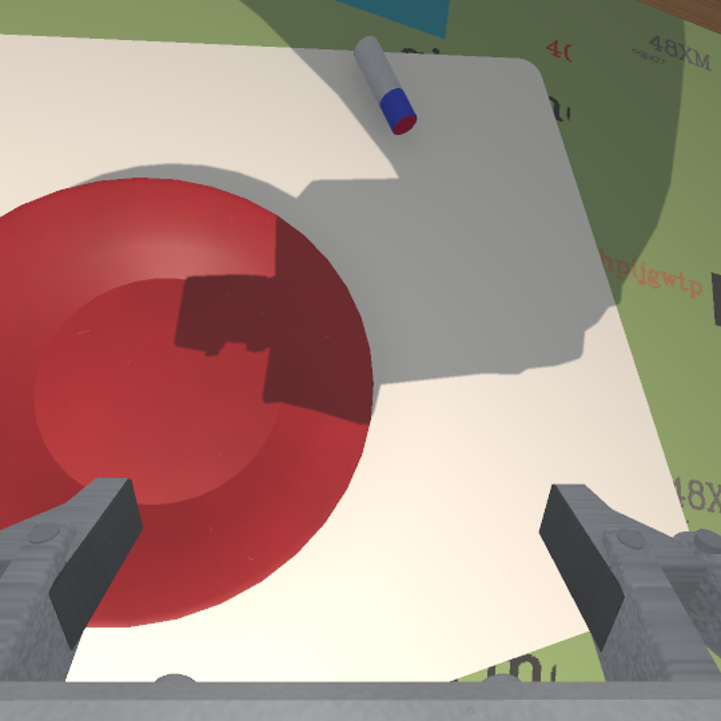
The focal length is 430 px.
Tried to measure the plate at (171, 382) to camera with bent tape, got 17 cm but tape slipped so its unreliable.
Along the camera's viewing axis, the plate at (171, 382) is 17.2 cm out.
